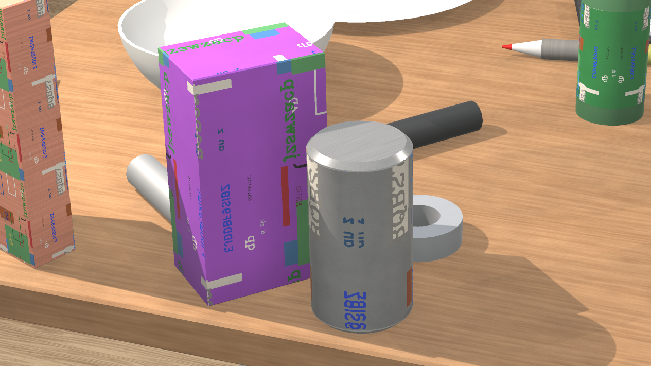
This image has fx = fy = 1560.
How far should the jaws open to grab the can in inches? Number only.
2.5

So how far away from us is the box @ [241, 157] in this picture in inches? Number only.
38.8

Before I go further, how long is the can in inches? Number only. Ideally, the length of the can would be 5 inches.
5.3

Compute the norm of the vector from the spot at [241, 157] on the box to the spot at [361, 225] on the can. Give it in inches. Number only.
3.7

